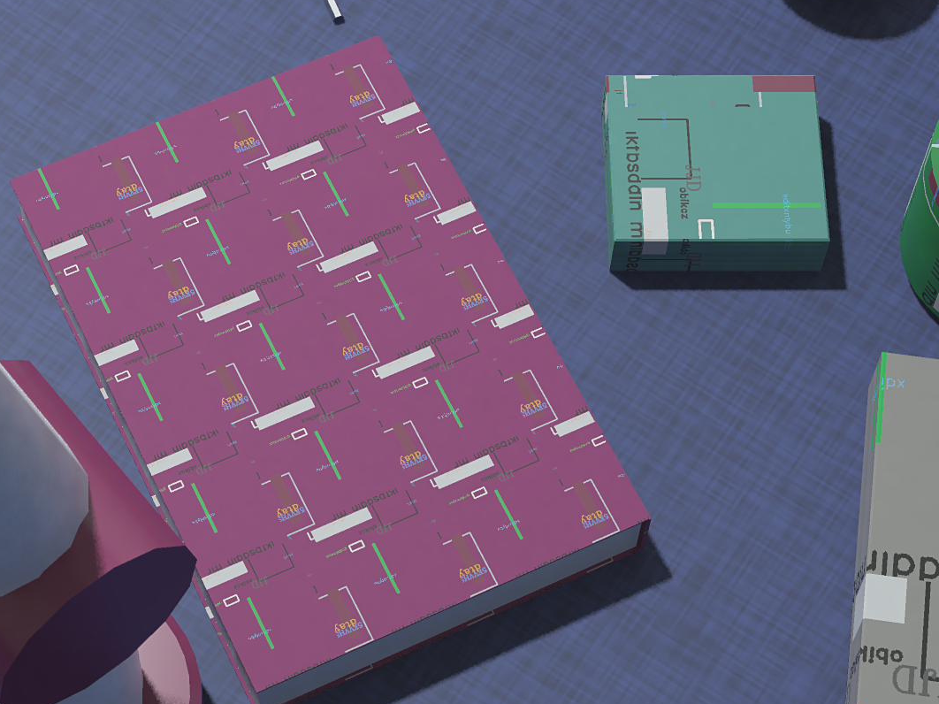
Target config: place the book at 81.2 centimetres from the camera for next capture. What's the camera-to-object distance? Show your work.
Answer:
Real span ≈ 16.3 cm
Endpoints: (132, 457), (513, 274)
Span in pixels = sqrt((513 - 132)^2 + (457 - 274)^2) = 423 px
Focal length ≈ 2830 px
Distance = focal length * real span / span in pixels = 2830 * 16.3 / 423 = 109.1 cm
